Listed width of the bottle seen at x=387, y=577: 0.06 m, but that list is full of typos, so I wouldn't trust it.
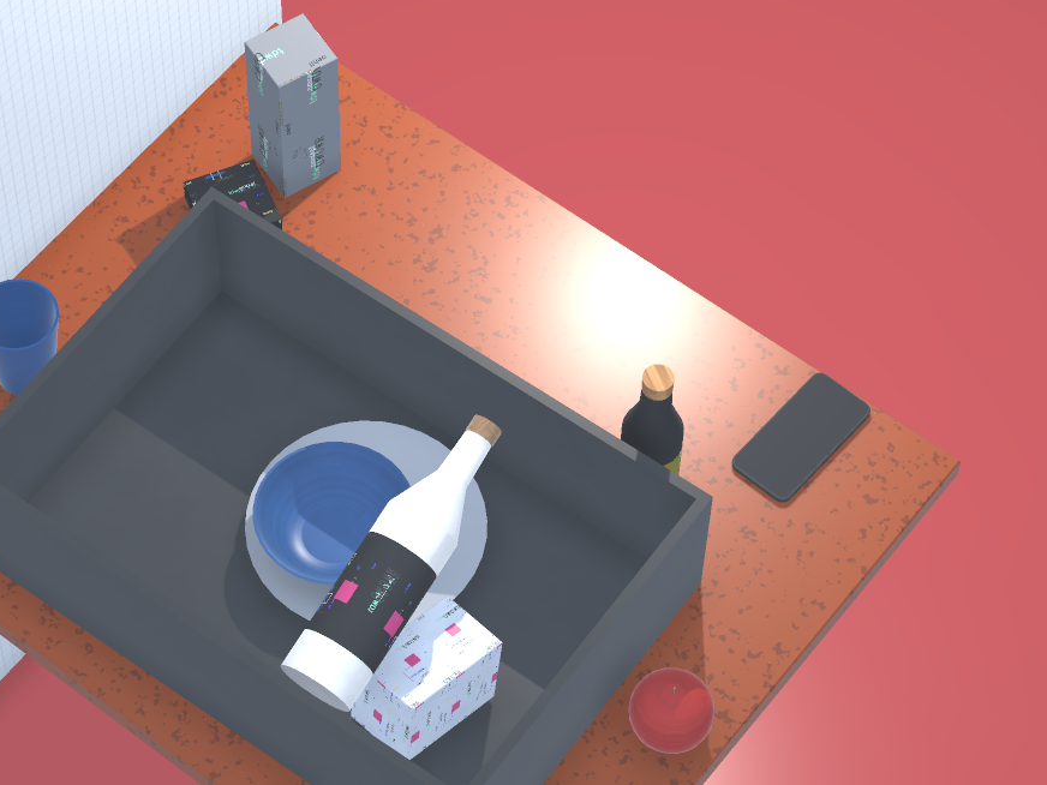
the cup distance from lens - 3.65 m
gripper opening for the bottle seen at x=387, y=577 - 0.07 m
